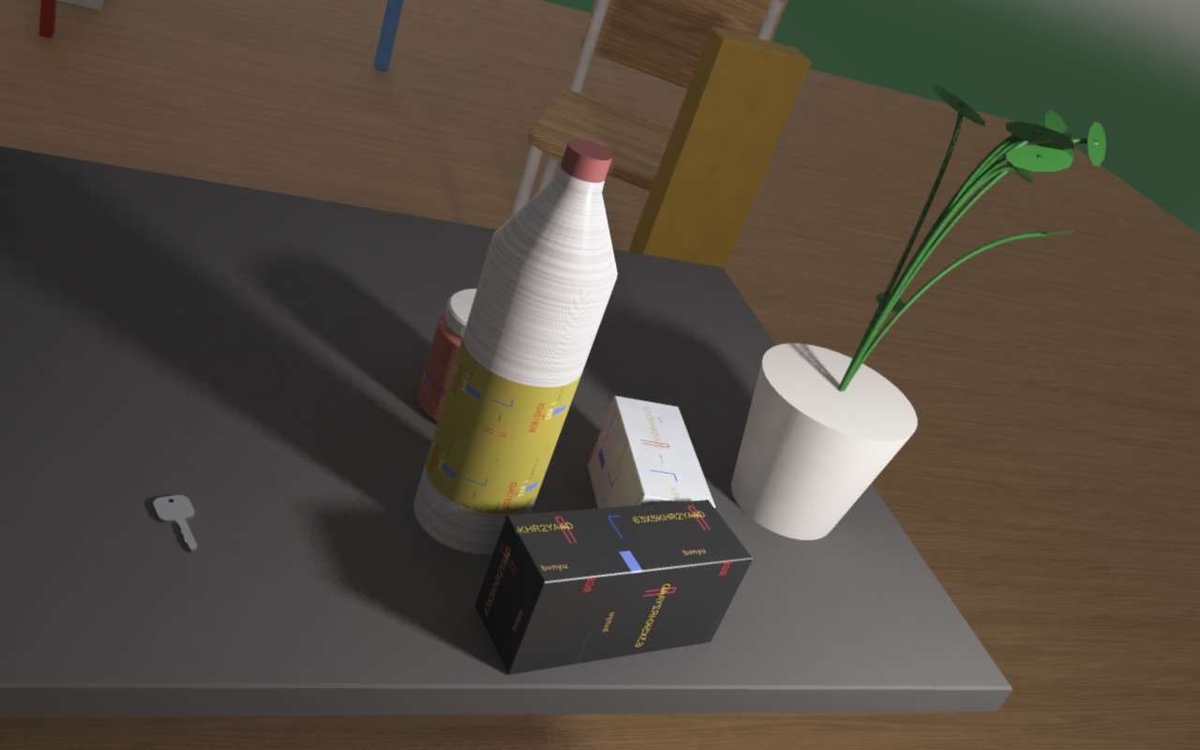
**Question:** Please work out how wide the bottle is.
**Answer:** 8.4cm

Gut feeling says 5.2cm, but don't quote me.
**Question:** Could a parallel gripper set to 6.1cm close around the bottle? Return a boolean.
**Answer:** false

